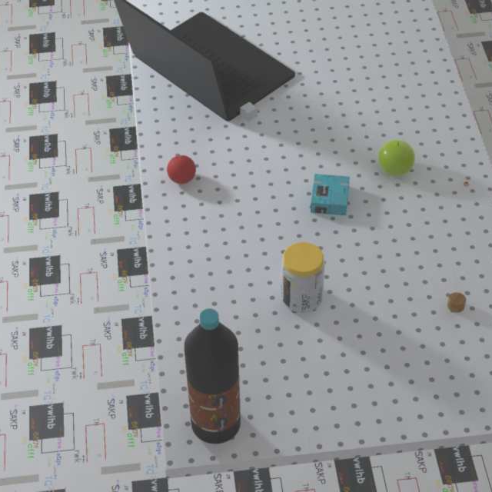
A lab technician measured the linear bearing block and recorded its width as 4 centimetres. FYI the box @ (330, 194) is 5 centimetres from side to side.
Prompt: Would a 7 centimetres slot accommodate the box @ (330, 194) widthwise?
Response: Yes

